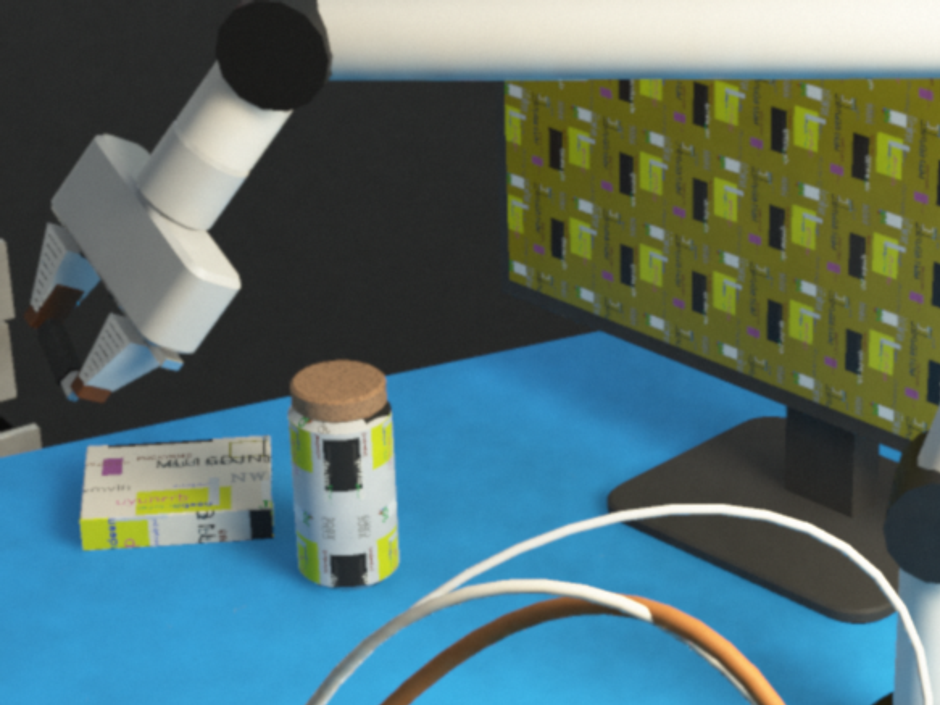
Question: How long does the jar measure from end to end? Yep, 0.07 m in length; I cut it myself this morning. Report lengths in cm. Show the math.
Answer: Real size = 7.0 cm (as stated)
So the length is 7.0 cm.
